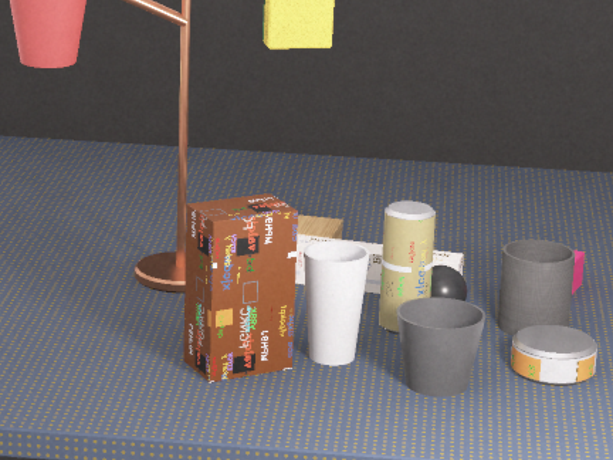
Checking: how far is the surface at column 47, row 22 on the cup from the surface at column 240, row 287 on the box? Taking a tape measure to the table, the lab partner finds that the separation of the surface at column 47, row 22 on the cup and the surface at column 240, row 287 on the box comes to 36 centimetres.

36 centimetres

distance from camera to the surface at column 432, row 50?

262 centimetres

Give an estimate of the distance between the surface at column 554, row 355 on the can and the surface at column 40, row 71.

101 centimetres

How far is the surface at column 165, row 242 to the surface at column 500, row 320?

44 centimetres

